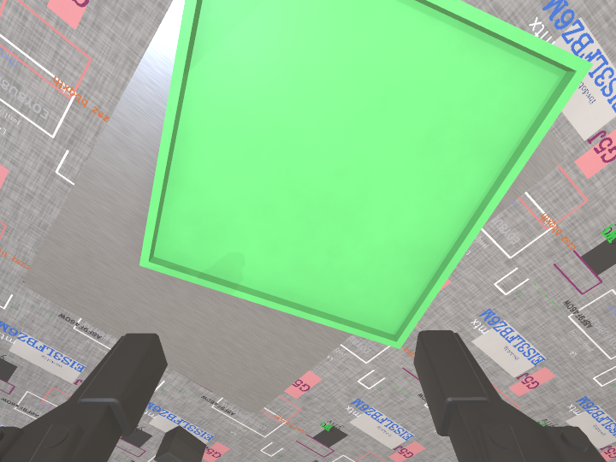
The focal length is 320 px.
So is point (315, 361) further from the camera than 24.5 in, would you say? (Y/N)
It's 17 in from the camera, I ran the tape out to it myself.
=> N
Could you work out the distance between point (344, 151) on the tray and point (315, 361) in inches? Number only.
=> 11.1
